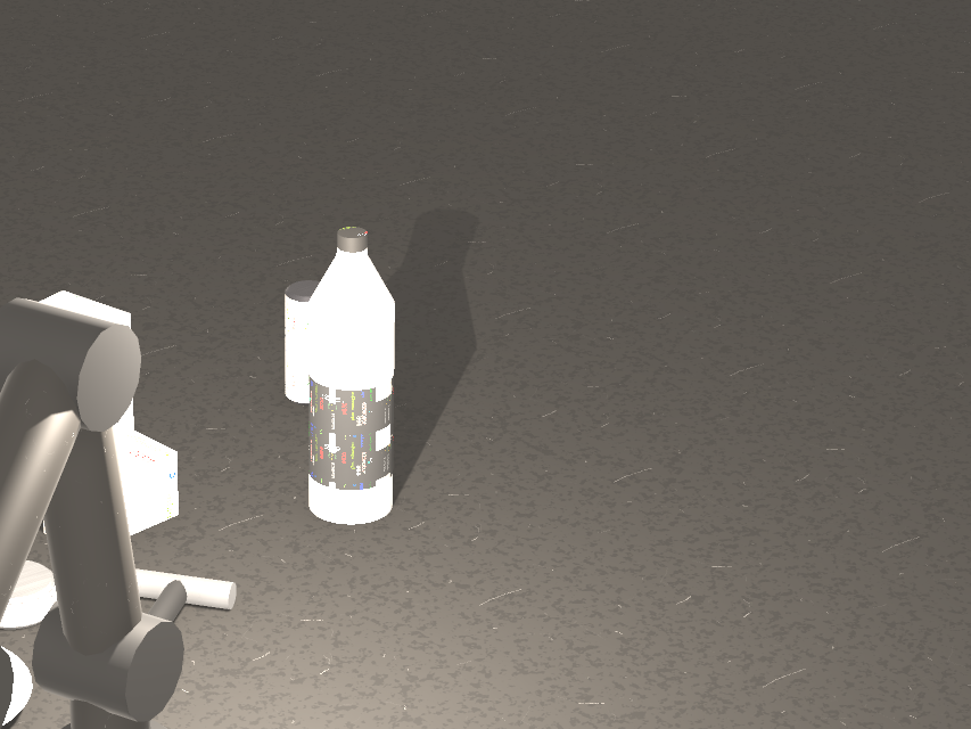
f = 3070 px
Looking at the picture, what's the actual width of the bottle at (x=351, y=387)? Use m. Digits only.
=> 0.09
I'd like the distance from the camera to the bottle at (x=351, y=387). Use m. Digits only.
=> 3.13
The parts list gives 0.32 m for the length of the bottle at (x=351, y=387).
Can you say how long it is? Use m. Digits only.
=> 0.32
